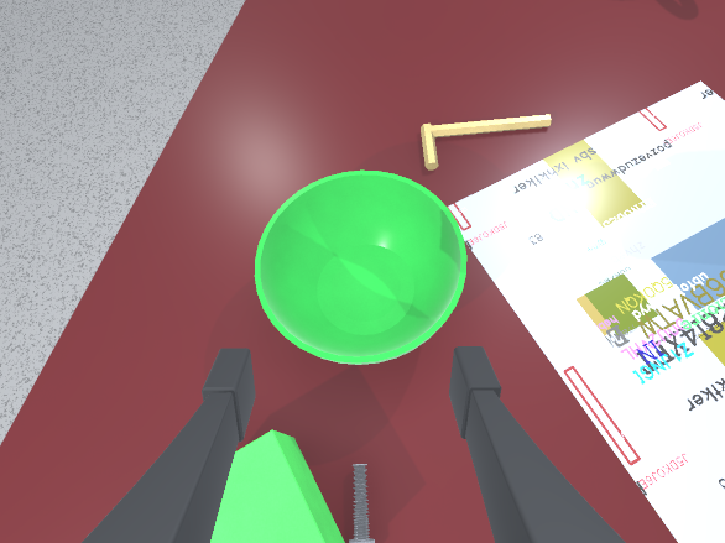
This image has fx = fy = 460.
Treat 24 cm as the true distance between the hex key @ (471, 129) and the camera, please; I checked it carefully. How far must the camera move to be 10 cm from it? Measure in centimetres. 14
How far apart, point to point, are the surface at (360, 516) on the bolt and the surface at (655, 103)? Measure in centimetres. 25
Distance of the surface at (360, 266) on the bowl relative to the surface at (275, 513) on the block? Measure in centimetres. 10.9
